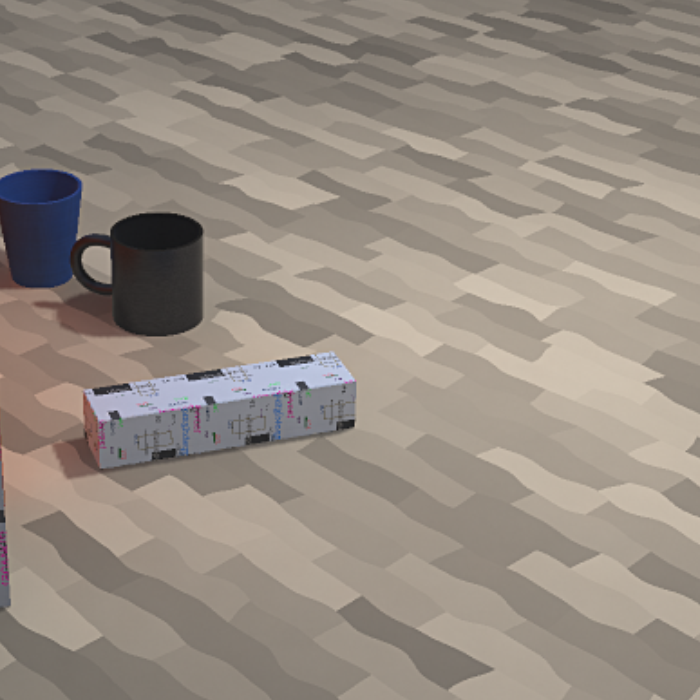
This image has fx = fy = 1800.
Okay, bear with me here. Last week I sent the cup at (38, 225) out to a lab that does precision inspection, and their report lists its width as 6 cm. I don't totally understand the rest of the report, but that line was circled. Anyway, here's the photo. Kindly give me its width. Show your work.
Actual size ≈ 6.0 cm (as stated)
There's nothing to calculate: the width is 6.0 cm.
